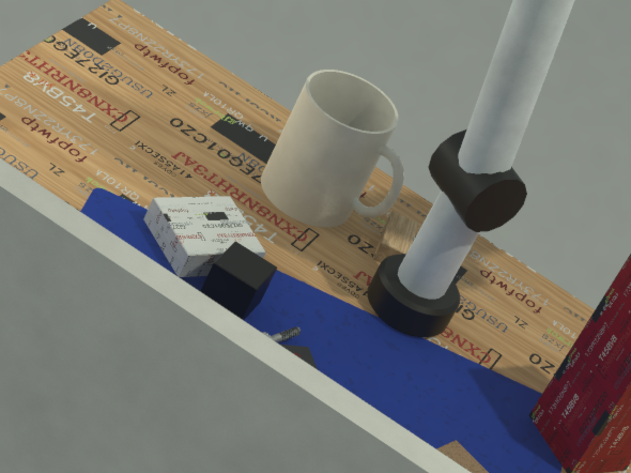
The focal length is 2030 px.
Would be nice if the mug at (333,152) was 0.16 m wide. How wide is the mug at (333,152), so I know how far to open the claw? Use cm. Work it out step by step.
Depth ≈ 185.7 cm
Edges: (285, 128), (403, 183)
Size in pixels = √((403 - 285)² + (183 - 128)²) = 130 px
True size = depth · size in pixels / focal length = 185.7 · 130 / 2030 = 11.9 cm
